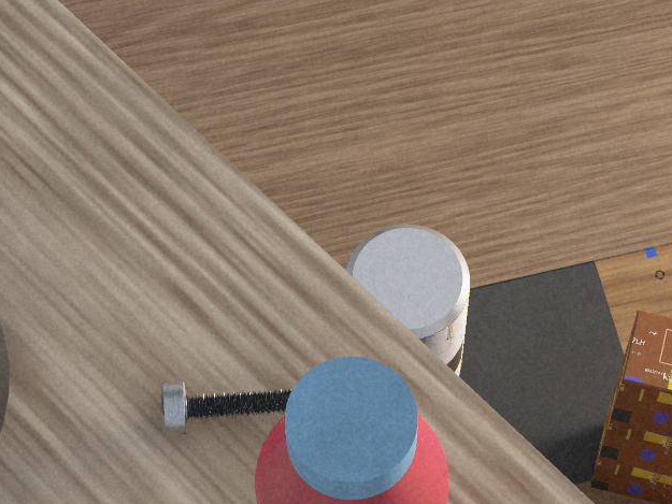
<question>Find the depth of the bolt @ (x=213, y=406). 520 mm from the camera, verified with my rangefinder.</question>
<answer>520 mm</answer>
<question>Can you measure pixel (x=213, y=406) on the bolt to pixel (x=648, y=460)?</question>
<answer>471 mm</answer>
